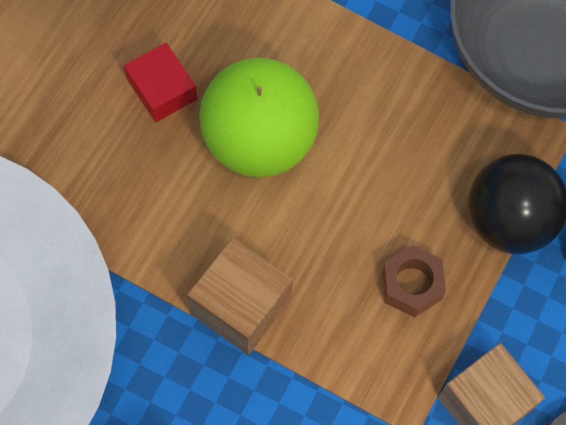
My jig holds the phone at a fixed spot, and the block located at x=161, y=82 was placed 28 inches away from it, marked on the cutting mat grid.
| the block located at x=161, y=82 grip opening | 1 inch |
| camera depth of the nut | 27 inches |
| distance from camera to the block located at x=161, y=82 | 28 inches |
